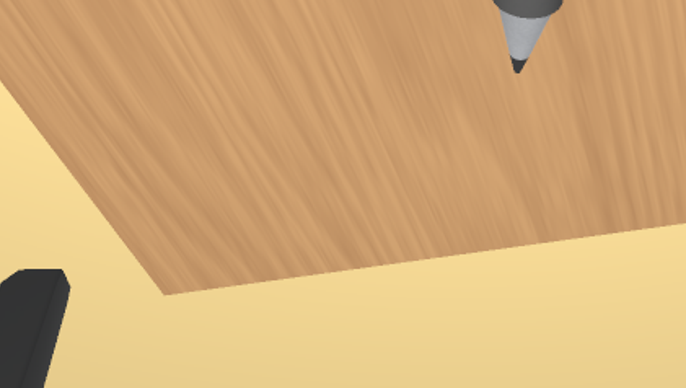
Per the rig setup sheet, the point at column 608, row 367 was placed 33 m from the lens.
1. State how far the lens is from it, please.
33 m can't be right. It looks like about 33 cm.
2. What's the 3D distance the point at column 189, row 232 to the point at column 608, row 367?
13.4 cm
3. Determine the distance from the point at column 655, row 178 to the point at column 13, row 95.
16 cm
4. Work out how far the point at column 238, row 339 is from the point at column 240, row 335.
0.3 cm
